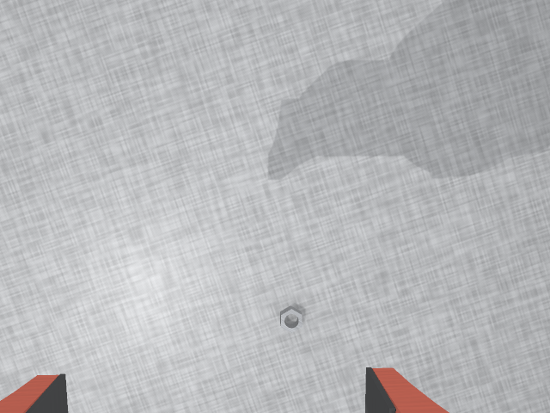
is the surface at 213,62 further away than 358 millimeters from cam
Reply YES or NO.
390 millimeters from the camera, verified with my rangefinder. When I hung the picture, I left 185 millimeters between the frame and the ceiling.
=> YES
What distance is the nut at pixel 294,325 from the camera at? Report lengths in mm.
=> 404 millimeters
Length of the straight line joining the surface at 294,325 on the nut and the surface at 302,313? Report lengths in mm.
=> 15 millimeters
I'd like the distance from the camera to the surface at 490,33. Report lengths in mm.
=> 405 millimeters
